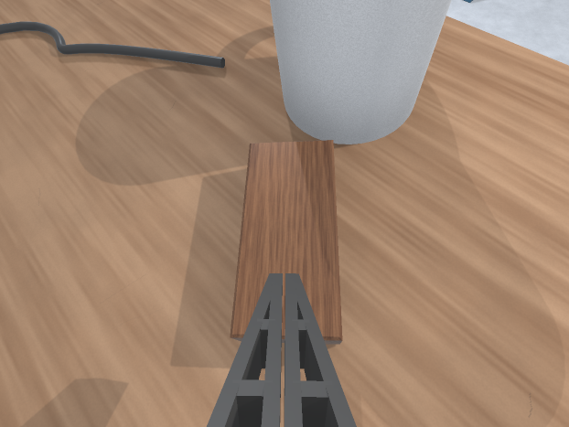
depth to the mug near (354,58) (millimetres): 126
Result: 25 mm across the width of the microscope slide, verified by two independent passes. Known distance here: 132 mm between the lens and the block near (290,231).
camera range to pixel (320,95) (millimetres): 149
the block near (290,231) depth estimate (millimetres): 132
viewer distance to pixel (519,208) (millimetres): 149
